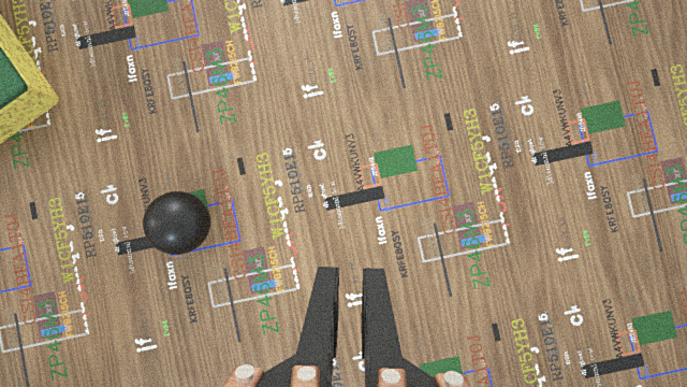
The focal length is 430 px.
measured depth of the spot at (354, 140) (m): 0.312
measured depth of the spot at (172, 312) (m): 0.308
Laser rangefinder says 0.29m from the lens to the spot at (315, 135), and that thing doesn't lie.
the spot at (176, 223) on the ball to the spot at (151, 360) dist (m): 0.104
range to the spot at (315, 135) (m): 0.29
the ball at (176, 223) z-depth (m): 0.25
